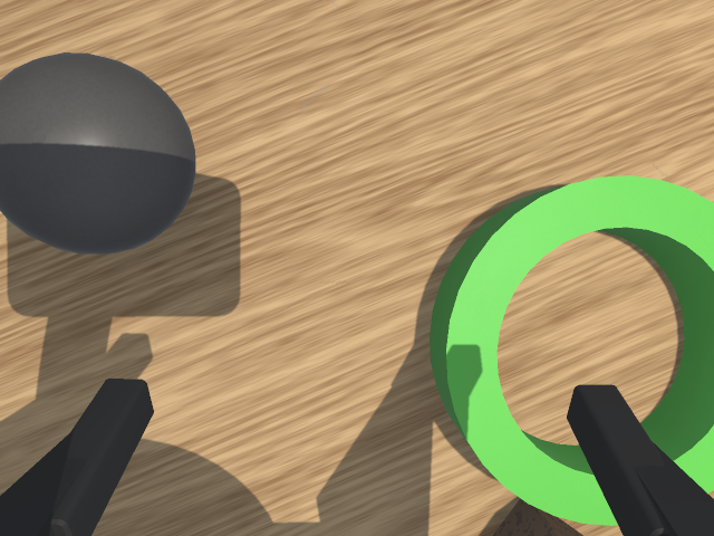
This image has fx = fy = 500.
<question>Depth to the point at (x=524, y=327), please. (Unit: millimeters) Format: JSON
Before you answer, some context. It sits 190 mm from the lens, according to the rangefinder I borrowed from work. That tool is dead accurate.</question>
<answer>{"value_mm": 190}</answer>
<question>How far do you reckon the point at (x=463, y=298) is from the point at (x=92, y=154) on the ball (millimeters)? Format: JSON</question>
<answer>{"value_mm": 113}</answer>
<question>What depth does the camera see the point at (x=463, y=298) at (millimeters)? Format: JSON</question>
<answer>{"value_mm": 161}</answer>
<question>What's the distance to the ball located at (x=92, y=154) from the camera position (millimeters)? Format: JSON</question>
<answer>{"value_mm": 124}</answer>
